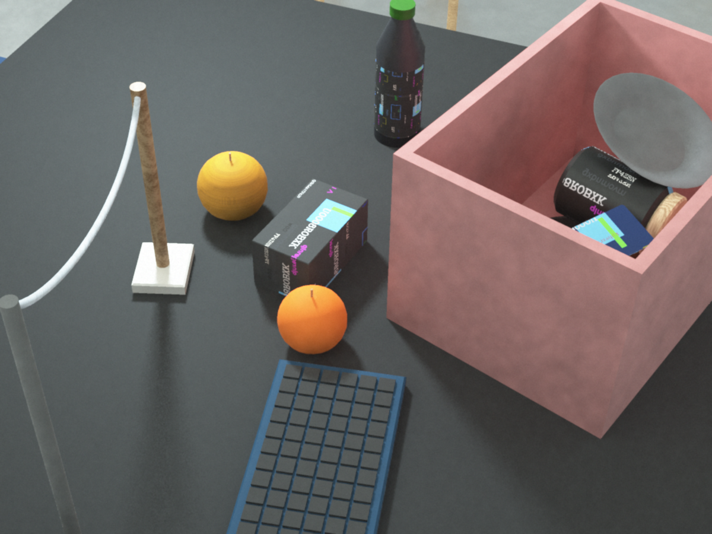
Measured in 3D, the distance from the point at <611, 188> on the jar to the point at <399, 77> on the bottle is 348 millimeters.
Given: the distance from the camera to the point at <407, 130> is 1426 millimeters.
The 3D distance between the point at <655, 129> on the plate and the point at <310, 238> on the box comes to 377 millimeters.
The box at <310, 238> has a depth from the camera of 1221 millimeters.
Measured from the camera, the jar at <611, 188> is 1126 millimeters away.
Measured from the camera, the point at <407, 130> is 1426 millimeters away.
